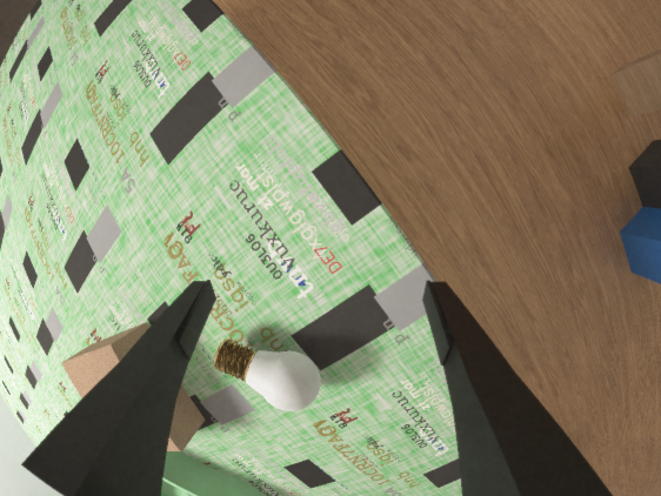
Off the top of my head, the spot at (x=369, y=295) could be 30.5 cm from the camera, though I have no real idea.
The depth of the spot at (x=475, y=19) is 68.5 cm.
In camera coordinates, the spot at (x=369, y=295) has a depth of 19.6 cm.
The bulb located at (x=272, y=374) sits 17.7 cm from the camera.
